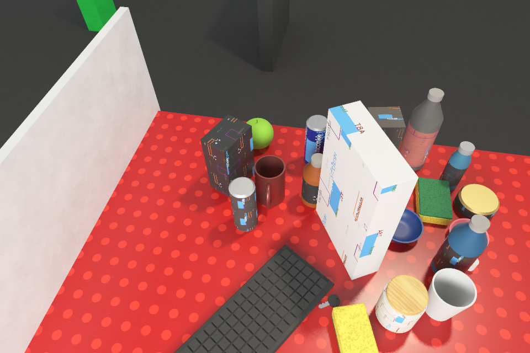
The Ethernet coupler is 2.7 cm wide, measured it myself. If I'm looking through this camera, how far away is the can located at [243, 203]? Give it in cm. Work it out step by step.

Real span ≈ 5.0 cm
Opposite edges: (231, 206), (256, 202)
Span in the image = √((256 − 231)² + (206 − 202)²) = 25 px
Focal length ≈ 400 px
Depth = focal length × real span / span in the image = 400 × 5.0 / 25 = 80.0 cm
